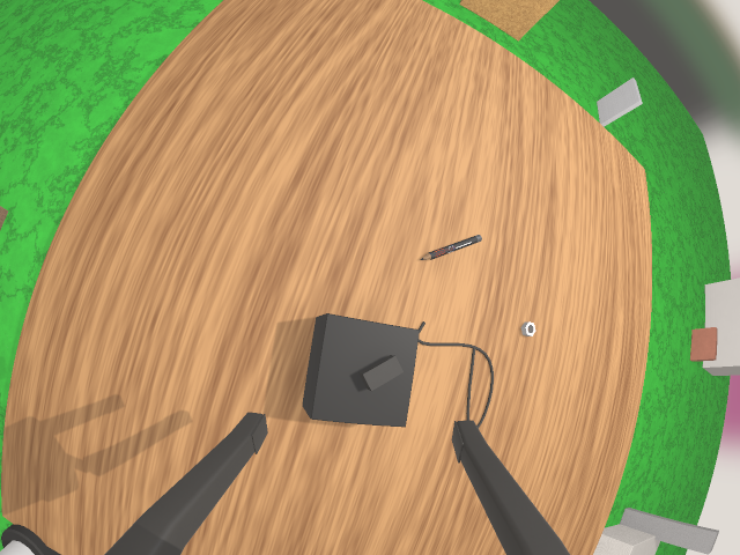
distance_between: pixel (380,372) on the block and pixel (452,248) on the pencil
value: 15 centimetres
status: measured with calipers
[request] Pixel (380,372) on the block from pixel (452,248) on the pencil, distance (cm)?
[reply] 15cm.
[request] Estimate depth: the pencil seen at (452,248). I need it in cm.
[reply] 31.8cm.
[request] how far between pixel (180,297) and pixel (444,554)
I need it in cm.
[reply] 35.5cm.
